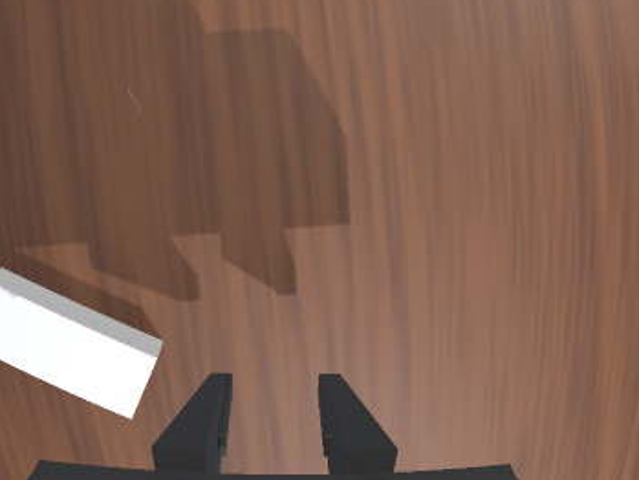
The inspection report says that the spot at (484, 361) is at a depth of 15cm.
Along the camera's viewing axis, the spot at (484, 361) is 15cm out.
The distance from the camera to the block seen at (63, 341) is 12cm.
